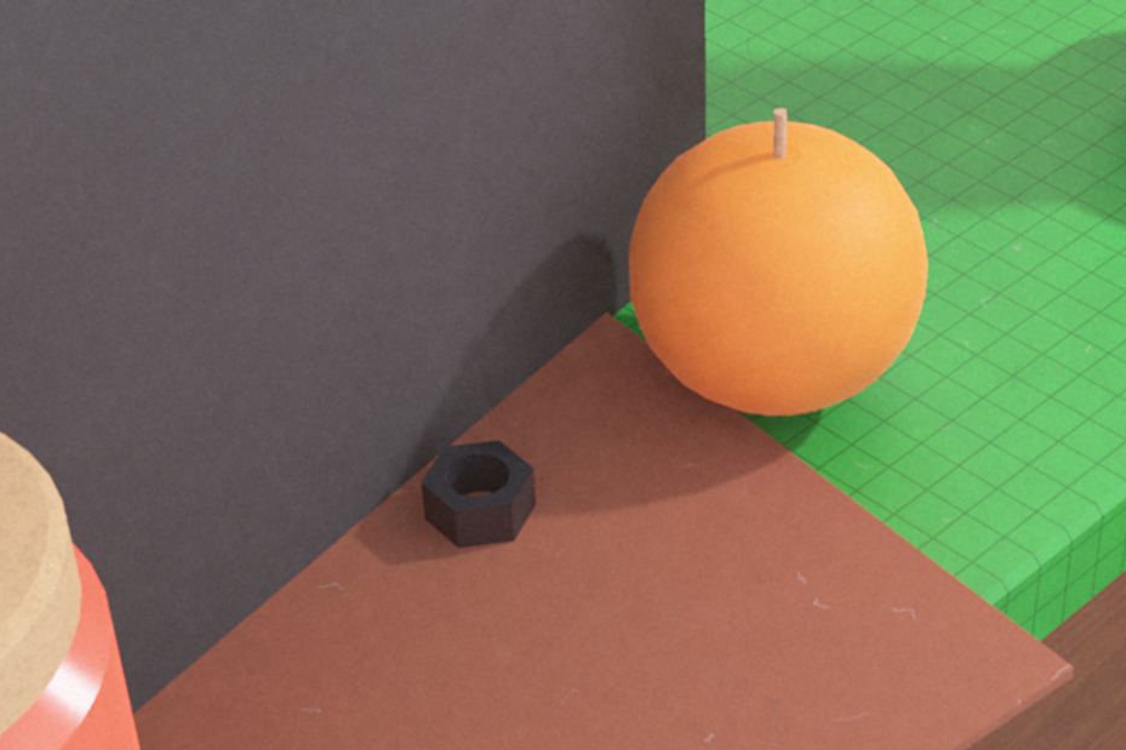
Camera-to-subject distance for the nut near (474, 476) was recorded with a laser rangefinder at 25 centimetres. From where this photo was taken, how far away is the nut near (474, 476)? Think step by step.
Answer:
Depth ≈ 25.0 cm, as given
Answer: 25.0 cm
